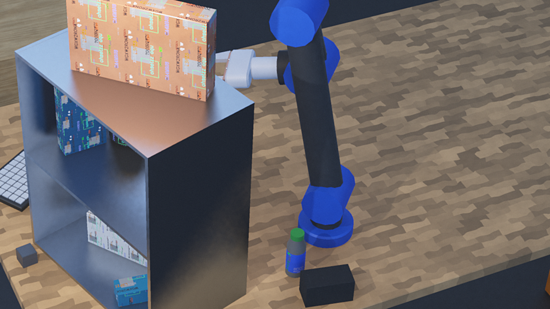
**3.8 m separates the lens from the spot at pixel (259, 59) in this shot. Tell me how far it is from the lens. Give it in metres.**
3.8 m.

